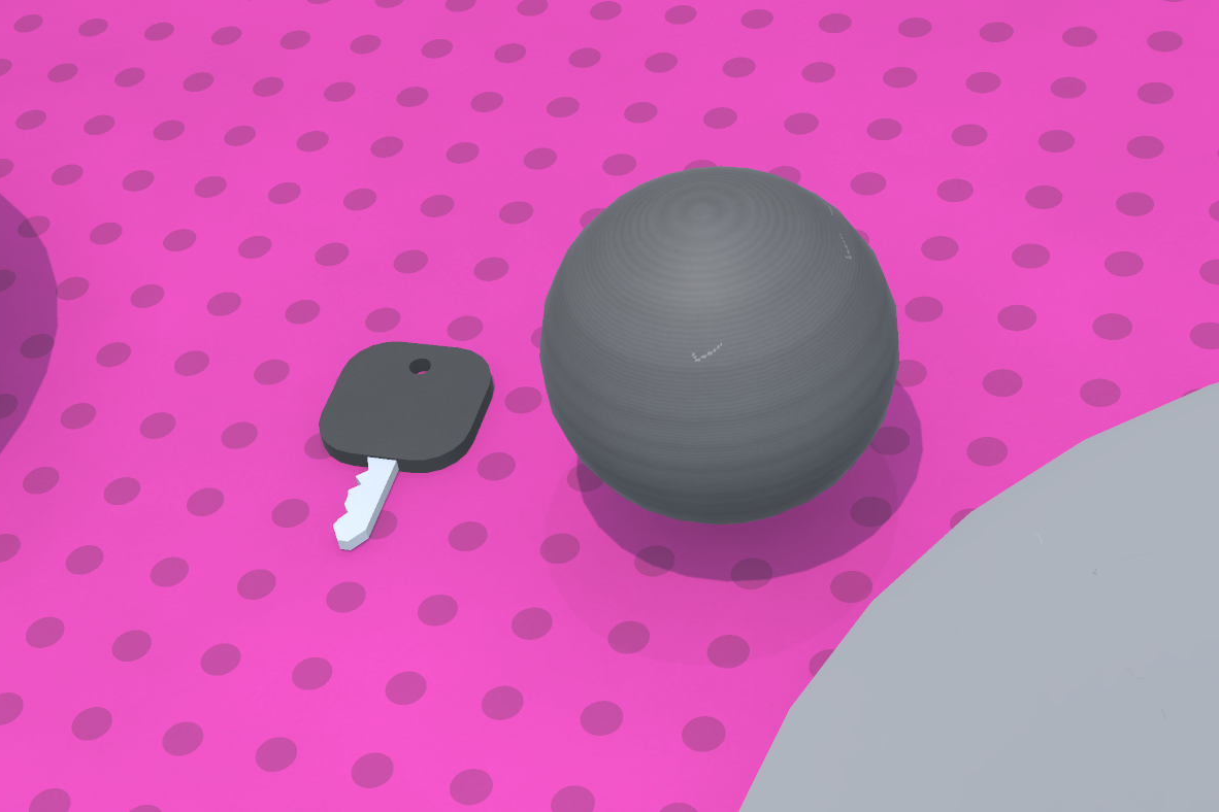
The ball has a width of 2.2 inches.
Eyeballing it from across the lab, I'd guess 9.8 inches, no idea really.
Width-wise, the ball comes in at 2.2 inches.
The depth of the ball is 13.6 inches.
